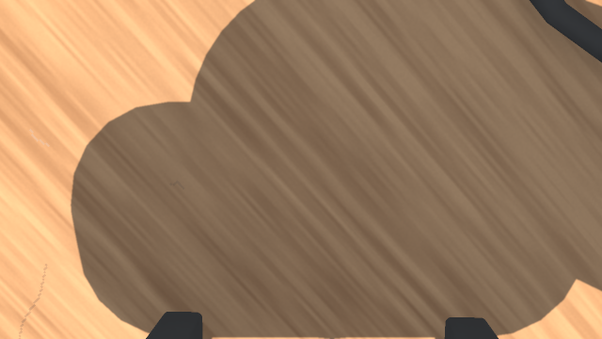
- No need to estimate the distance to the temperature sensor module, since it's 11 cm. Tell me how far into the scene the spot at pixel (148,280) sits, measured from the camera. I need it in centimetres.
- Around 14 cm.
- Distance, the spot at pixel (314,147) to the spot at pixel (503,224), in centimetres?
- Around 5 cm.
